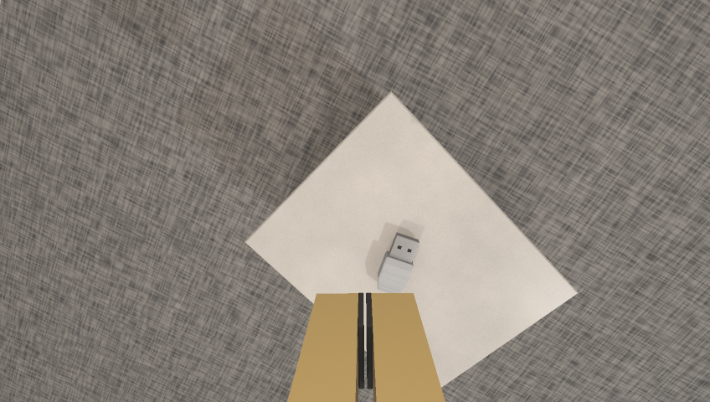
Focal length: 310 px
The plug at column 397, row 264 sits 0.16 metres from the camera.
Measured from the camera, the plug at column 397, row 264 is 0.16 metres away.
